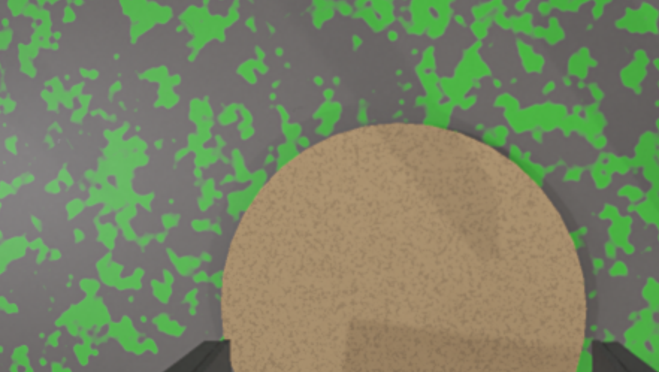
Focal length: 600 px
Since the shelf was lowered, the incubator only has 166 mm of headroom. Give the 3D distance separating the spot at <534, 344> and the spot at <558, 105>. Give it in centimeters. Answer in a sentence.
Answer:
That's roughly 6.5 centimetres.
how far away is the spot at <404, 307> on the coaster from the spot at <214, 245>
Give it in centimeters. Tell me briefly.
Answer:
Roughly 5.8 centimetres.
